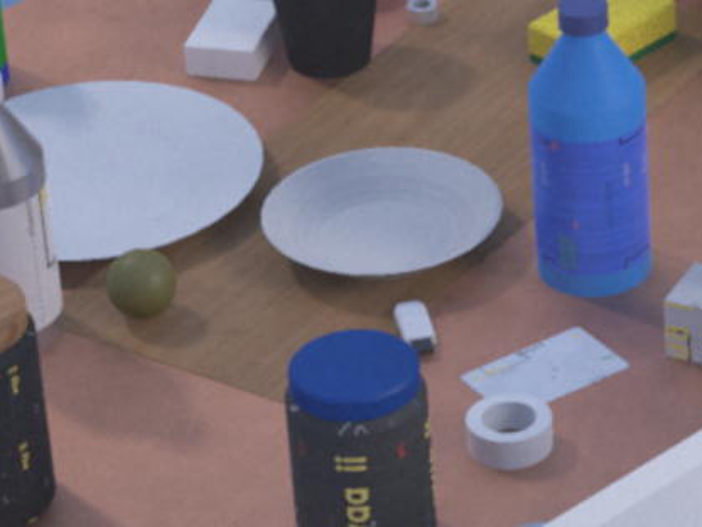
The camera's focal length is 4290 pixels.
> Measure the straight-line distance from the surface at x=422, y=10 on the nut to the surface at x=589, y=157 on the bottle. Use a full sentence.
As the crow flies, the surface at x=422, y=10 on the nut to the surface at x=589, y=157 on the bottle is 0.37 m.
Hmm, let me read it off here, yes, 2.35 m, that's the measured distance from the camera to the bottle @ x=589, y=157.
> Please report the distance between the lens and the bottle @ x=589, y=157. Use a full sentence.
The distance from the camera to the bottle @ x=589, y=157 is 2.35 m.
